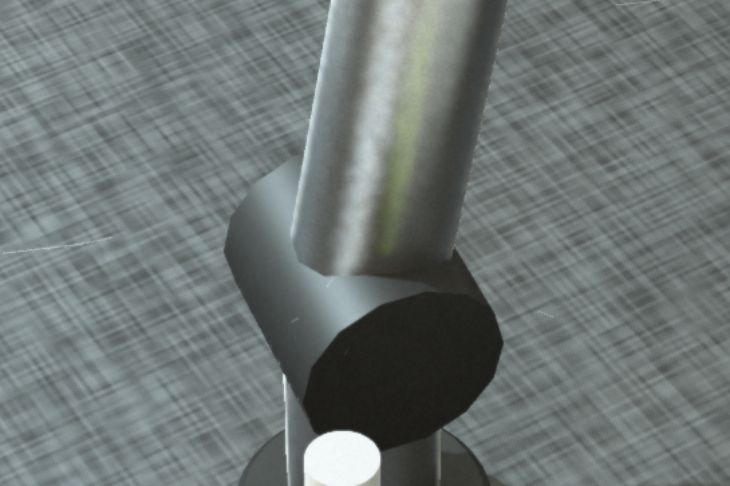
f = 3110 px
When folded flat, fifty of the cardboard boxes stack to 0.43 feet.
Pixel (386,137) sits 4.2 feet from the camera.
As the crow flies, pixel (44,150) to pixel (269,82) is 0.4 feet.
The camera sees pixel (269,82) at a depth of 5.7 feet.
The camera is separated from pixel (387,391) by 4.4 feet.
